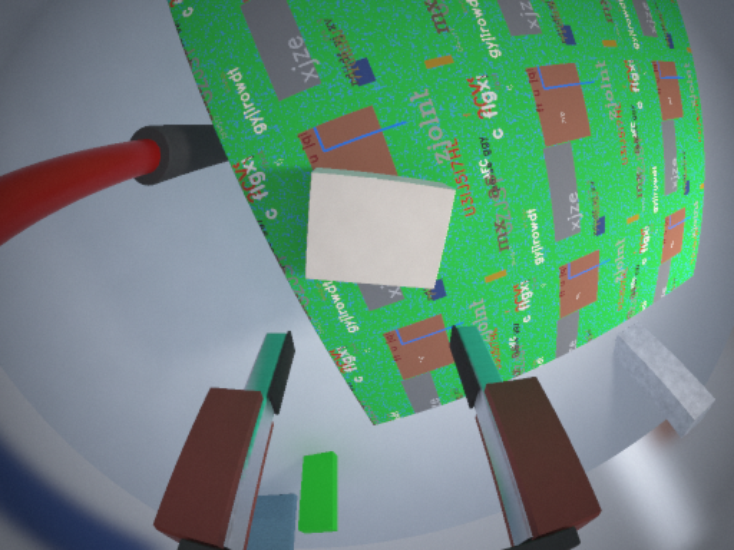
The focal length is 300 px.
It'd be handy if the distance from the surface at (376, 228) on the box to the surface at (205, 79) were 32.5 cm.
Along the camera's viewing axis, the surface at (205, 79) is 31.6 cm out.
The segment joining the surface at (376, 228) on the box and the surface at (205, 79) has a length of 31.8 cm.
